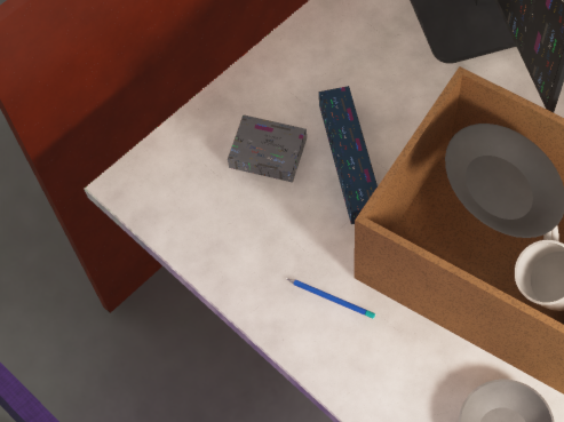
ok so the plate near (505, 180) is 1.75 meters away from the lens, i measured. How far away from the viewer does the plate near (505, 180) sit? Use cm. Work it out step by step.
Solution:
Depth = 175.0 cm (from the question)
There's nothing to calculate: the depth is 175.0 cm.
